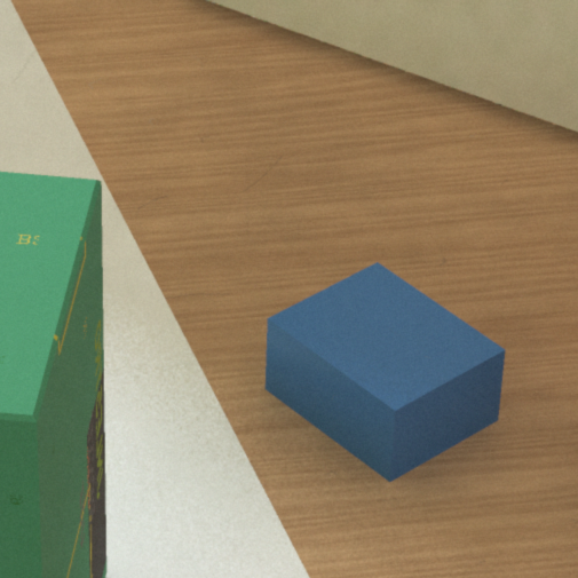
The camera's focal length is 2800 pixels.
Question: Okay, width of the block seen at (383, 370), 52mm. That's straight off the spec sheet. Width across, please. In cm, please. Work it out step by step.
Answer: Real span ≈ 5.2 cm (your figure)
There's nothing to calculate: the width is 5.2 cm.
